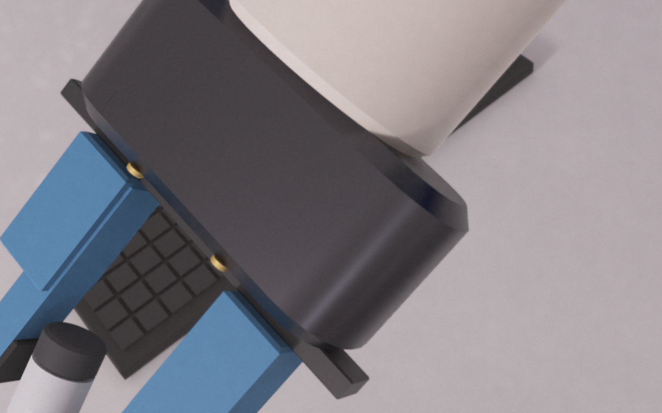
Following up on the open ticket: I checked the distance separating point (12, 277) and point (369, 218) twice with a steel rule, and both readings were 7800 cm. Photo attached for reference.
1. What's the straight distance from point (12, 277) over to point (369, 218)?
About 47.6 cm, going by the photo. Is 7800 cm a typo?
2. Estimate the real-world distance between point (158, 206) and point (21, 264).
approximately 36.6 cm
